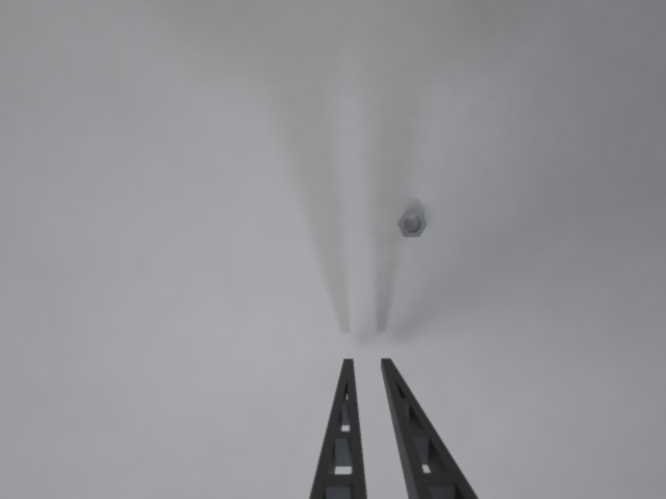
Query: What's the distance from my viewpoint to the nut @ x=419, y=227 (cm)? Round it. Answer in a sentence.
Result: The nut @ x=419, y=227 sits 13 centimeters from the camera.
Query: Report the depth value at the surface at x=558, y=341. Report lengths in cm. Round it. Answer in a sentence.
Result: The surface at x=558, y=341 is at a depth of 14 centimeters.
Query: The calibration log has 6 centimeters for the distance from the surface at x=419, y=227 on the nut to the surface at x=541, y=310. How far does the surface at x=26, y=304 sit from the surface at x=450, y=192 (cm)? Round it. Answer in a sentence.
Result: Between the surface at x=450, y=192 and the surface at x=26, y=304, the distance is 17 centimeters.
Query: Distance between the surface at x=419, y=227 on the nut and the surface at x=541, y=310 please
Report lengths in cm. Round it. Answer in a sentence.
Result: Measured point to point, the surface at x=419, y=227 on the nut and the surface at x=541, y=310 are 6 centimeters apart.
